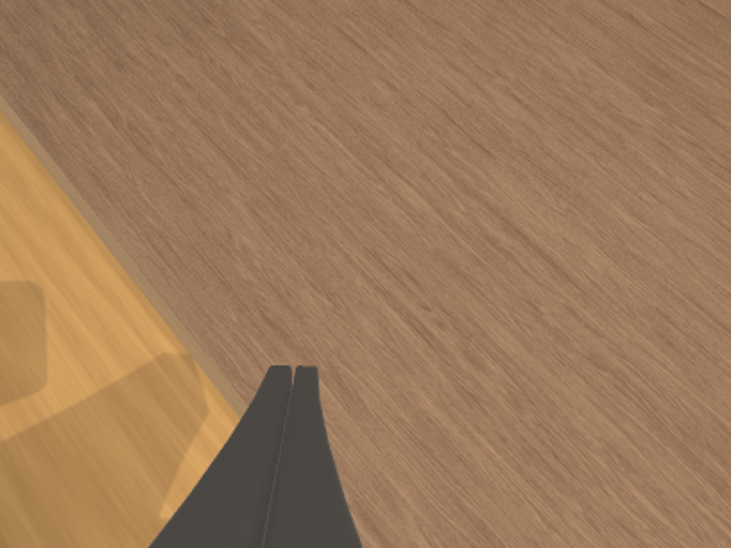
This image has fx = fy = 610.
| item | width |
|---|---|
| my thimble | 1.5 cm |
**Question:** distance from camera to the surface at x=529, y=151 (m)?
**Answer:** Looks like 1.068 metres.

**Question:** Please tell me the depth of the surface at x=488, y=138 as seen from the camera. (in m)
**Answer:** Close to 1.079 metres.

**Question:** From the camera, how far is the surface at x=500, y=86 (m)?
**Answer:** Close to 1.107 metres.

